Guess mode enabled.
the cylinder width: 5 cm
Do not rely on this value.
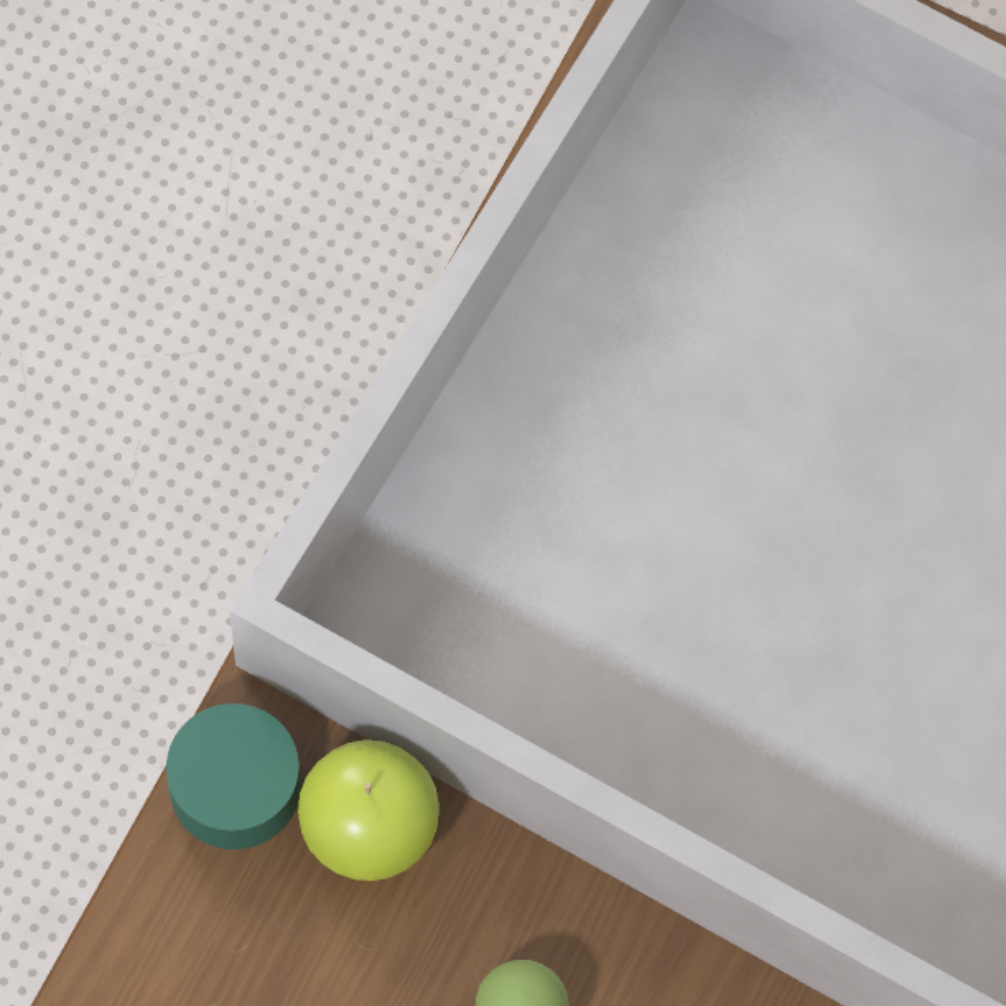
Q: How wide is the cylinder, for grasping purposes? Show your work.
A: Depth ≈ 210.7 cm
Opposite edges: (167, 776), (298, 776)
Apparent span = 298 - 167 = 131 px
Focal length ≈ 4890 px
Real span = depth × apparent span / focal length = 210.7 × 131 / 4890 = 5.6 cm
